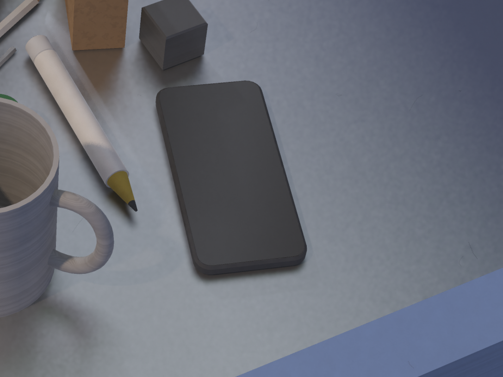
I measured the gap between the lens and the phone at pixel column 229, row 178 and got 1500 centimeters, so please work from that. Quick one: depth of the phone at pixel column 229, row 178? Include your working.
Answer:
1500 centimeters can't be right, so I'll go by the picture.
Actual span ≈ 7.1 cm
Edges: (176, 189), (282, 164)
Span in pixels = sqrt((282 - 176)^2 + (189 - 164)^2) = 109 px
Focal length ≈ 1700 px
Depth = focal length * actual span / span in pixels = 1700 * 7.1 / 109 = 110.7 cm
